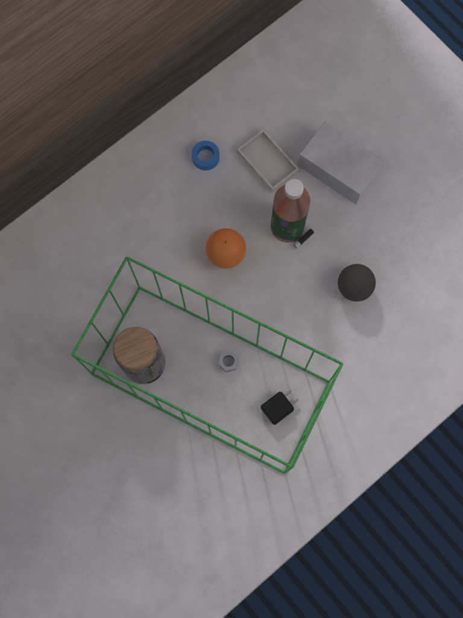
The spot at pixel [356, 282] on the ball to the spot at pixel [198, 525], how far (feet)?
1.6 feet.
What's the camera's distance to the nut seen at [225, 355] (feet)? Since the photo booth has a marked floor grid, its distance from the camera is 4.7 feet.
4.7 feet.
